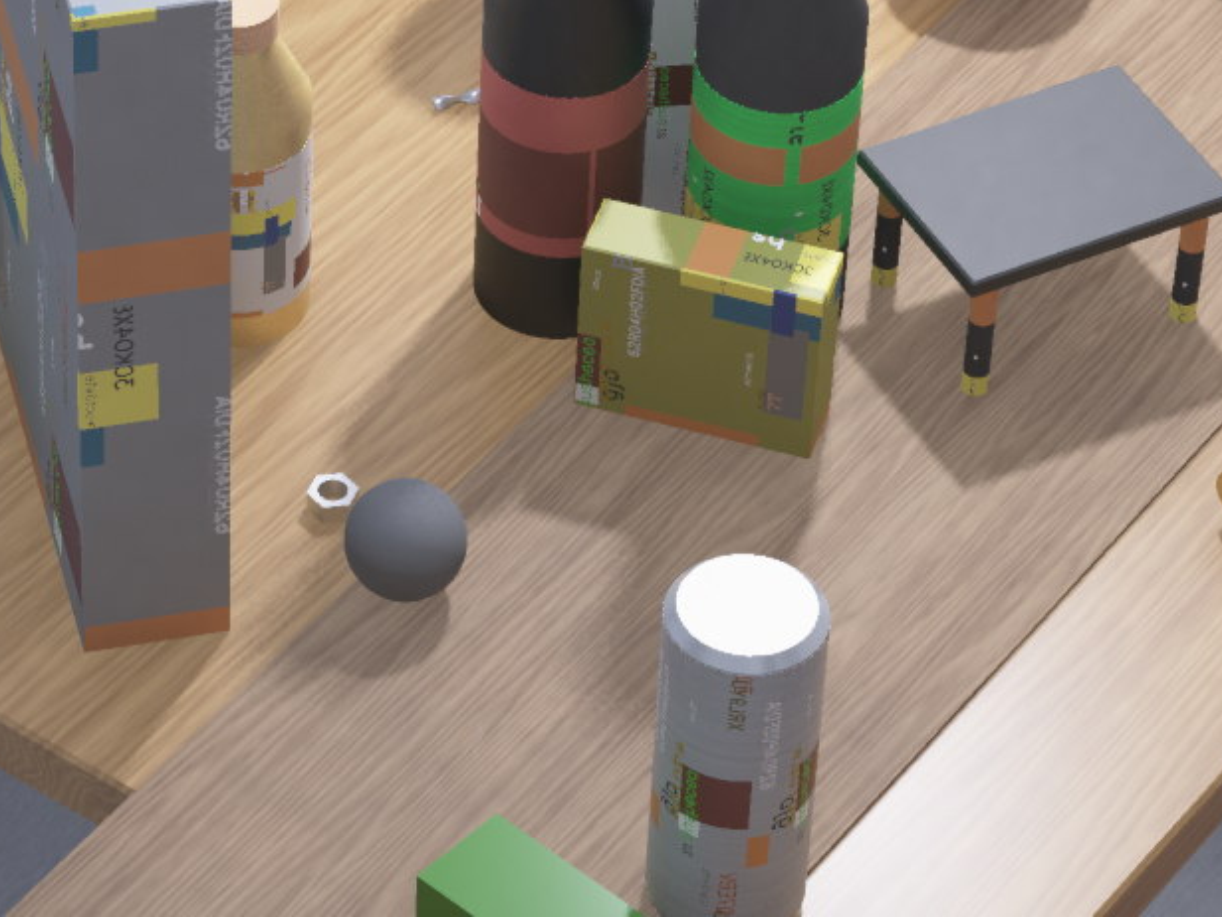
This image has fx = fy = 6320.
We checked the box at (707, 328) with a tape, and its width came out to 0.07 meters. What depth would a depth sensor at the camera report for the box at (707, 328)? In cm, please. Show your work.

True size ≈ 7.0 cm (your figure)
Endpoints: (580, 299), (833, 357)
Size in the image = √((833 − 580)² + (357 − 299)²) = 260 px
Depth = focal length × true size / size in the image = 6320 × 7.0 / 260 = 170.2 cm
